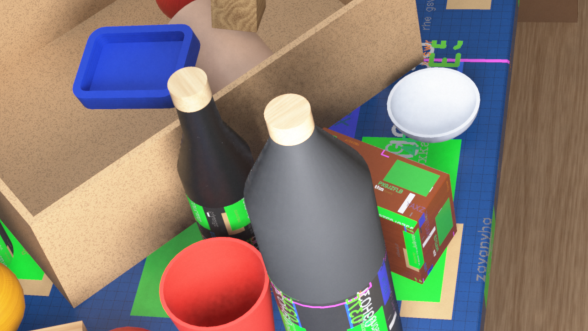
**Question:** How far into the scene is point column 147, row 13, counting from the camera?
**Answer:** 142.3 centimeters

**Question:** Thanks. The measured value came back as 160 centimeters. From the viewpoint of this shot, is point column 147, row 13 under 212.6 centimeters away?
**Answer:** yep

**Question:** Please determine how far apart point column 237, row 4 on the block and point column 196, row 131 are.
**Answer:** 25.3 centimeters

